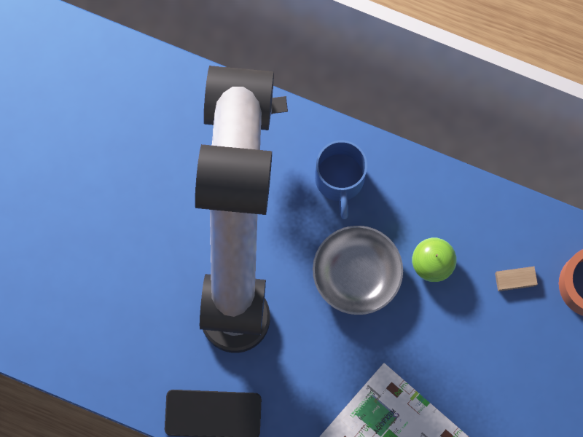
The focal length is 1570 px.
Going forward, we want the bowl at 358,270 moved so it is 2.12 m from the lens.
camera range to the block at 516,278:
2.37 m
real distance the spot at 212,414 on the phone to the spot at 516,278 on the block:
0.5 m
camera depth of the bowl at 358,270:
2.38 m
